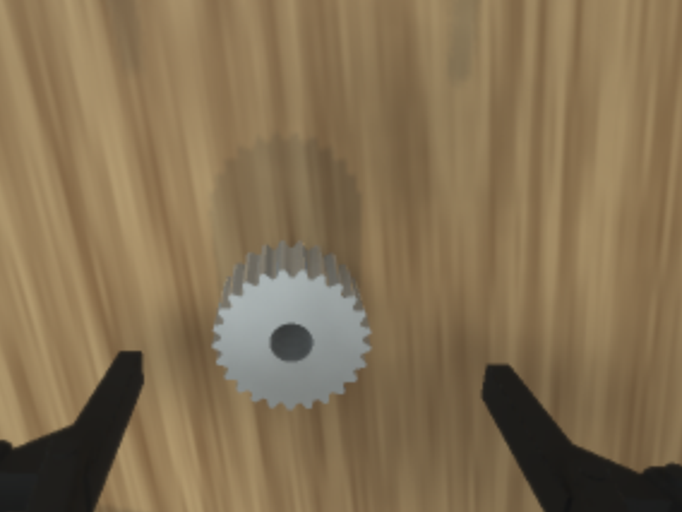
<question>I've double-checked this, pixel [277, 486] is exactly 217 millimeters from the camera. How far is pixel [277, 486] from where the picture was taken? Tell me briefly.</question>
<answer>Depth: 217 millimeters.</answer>
